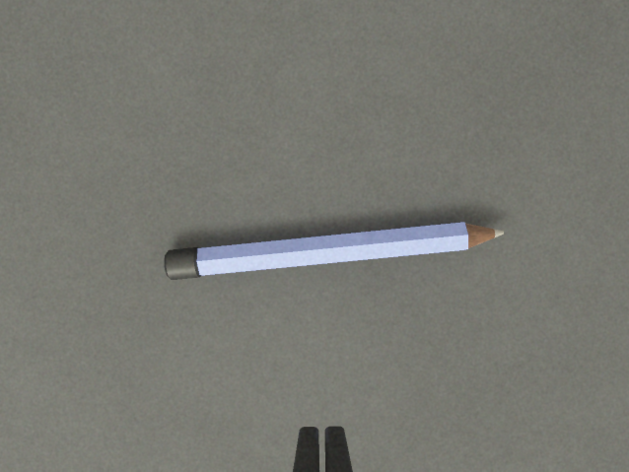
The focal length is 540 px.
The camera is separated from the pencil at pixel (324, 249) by 18.2 cm.
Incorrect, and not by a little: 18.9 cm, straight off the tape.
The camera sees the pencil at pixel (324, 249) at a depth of 18.9 cm.
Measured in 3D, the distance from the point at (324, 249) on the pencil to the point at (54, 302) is 10.9 cm.
